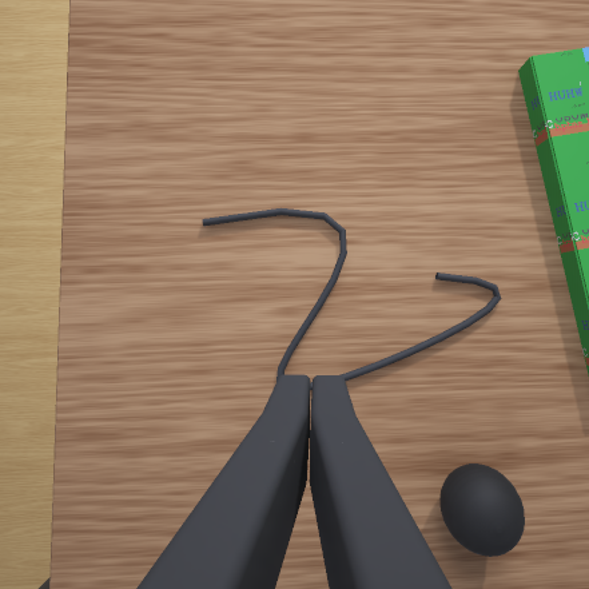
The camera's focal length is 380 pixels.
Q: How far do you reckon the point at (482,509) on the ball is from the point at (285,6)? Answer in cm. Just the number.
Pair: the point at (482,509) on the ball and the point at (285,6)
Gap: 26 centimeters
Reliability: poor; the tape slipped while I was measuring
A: 29.9
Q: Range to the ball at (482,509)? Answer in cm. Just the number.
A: 17.8
